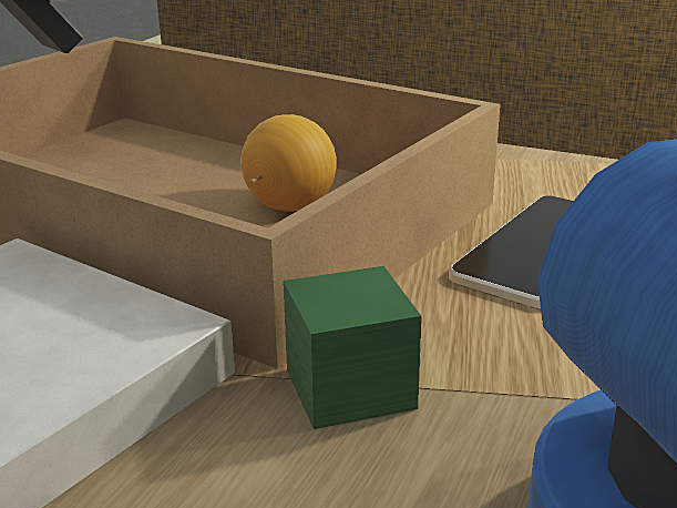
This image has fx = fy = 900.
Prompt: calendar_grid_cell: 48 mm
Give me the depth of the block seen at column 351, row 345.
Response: around 409 mm

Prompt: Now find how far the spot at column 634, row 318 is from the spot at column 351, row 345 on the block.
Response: around 150 mm

